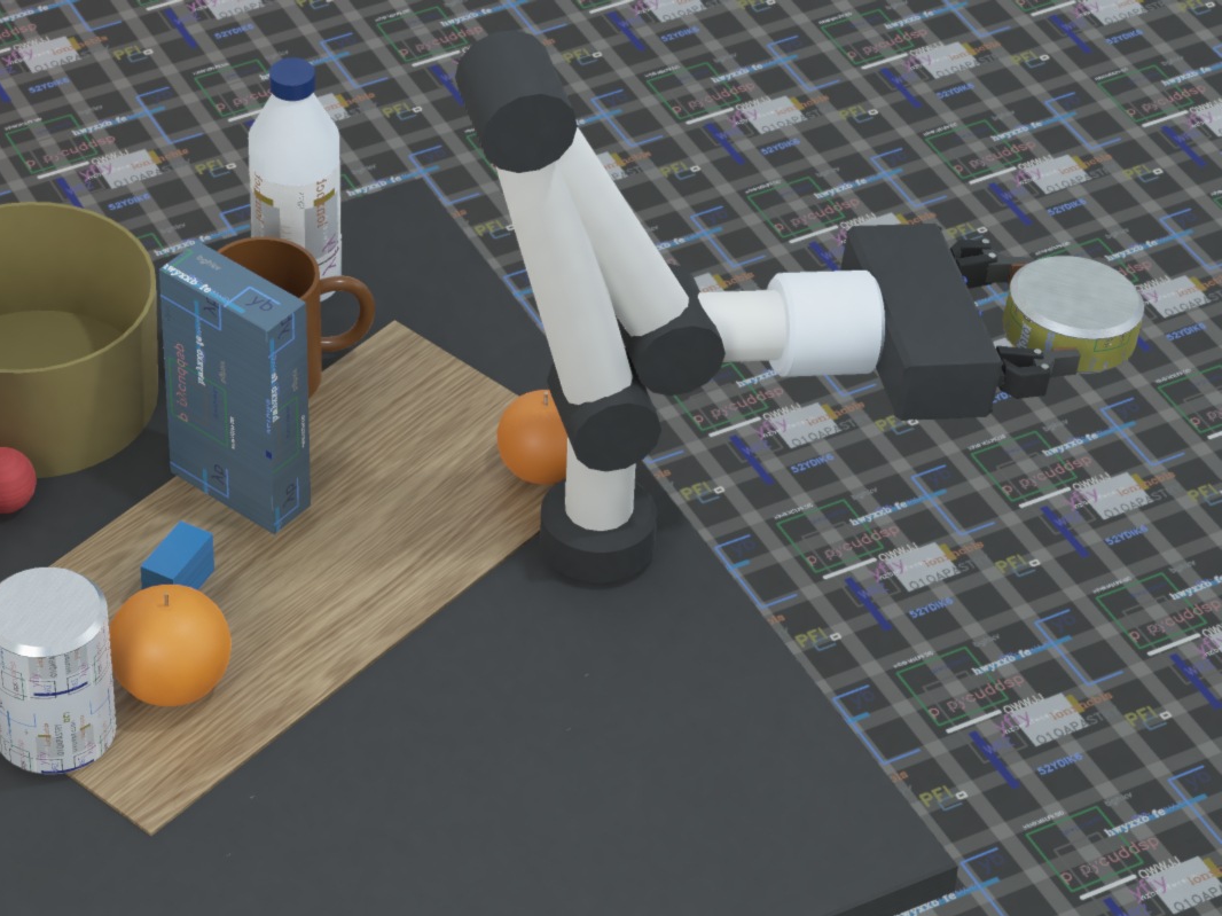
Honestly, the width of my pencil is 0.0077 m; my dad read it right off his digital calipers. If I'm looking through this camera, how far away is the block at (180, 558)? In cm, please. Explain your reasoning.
Actual size ≈ 4.2 cm
Edge pixels: (150, 555), (213, 555)
Apparent size = 213 - 150 = 63 px
Focal length ≈ 3890 px
Depth = focal length × actual size / apparent size = 3890 × 4.2 / 63 = 259.3 cm
